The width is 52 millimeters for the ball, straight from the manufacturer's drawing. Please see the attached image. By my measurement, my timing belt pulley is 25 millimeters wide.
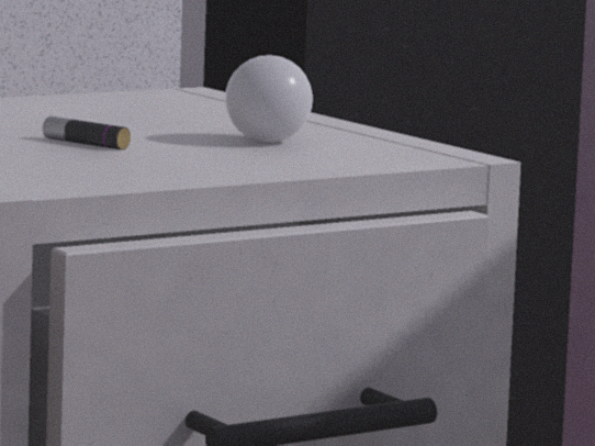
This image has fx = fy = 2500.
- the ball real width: 52 millimeters
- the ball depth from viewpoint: 1507 millimeters
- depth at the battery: 1497 millimeters
